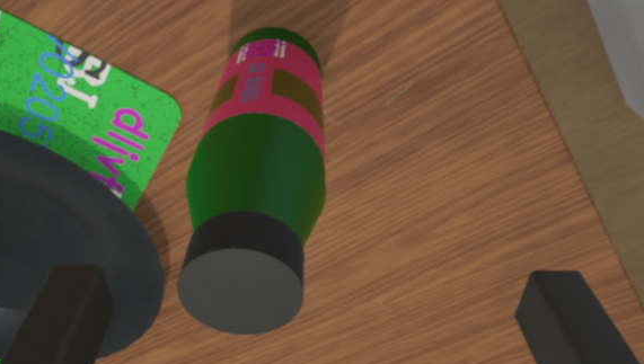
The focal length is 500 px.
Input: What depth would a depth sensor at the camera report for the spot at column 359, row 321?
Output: The spot at column 359, row 321 sits about 32.3 centimetres away.
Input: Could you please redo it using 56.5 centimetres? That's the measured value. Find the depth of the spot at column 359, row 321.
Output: That's given as 56.5 centimetres.
